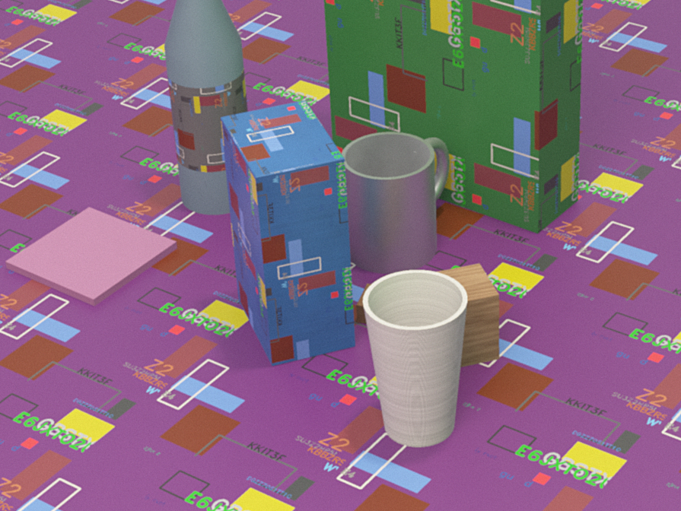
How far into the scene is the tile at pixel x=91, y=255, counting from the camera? 143.8 cm
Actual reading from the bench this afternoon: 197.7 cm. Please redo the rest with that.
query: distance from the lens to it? 197.7 cm
